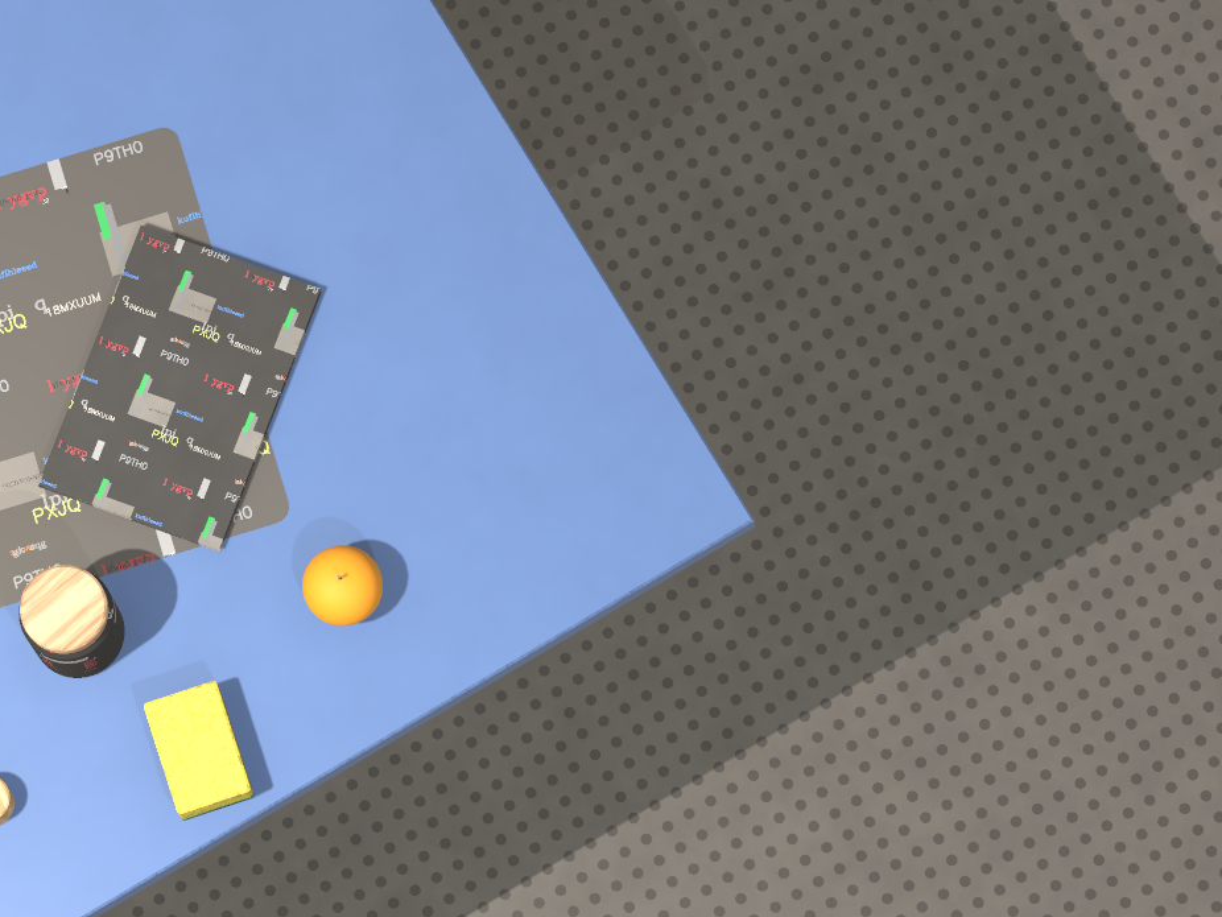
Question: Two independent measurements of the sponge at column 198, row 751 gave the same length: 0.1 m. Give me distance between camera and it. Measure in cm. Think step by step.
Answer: Real size = 10.0 cm (your figure)
Opposite edges: (179, 691), (217, 809)
Apparent size = √((217 - 179)² + (809 - 691)²) = 124 px
Focal length ≈ 6260 px
Distance = focal length · real size / apparent size = 6260 · 10.0 / 124 = 504.8 cm
